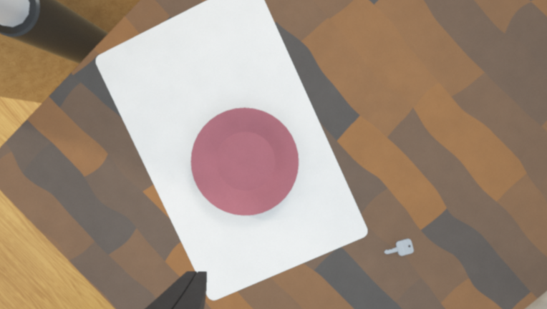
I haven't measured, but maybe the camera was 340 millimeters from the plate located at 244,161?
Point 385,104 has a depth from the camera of 427 millimeters.
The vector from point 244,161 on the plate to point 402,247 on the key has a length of 280 millimeters.
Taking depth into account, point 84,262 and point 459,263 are 603 millimeters apart.
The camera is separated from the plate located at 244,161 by 428 millimeters.
